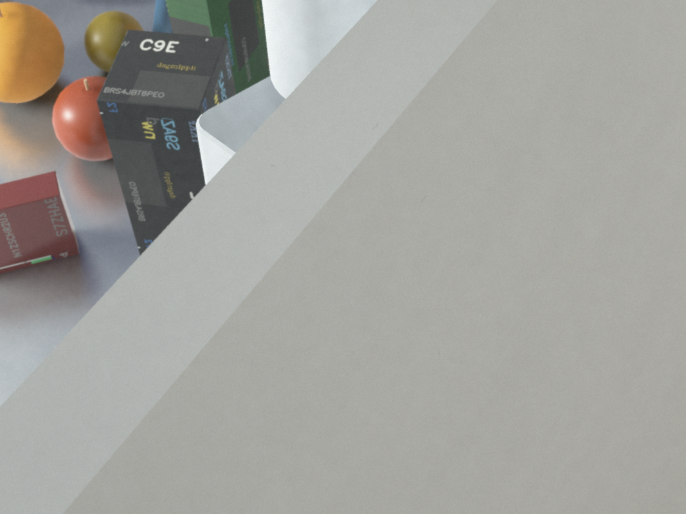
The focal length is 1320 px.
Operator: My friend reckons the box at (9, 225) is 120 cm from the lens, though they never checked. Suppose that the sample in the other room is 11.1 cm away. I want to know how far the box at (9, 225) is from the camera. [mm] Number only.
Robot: 958
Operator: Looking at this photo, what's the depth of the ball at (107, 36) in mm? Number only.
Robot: 1090
